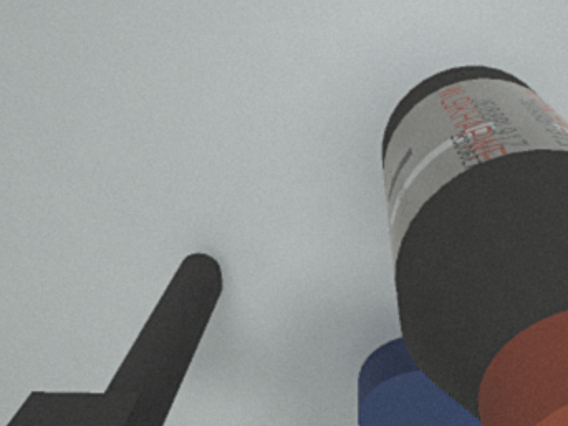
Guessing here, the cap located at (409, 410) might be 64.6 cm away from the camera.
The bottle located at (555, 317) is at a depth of 6.5 cm.
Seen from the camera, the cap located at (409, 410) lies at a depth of 17.7 cm.
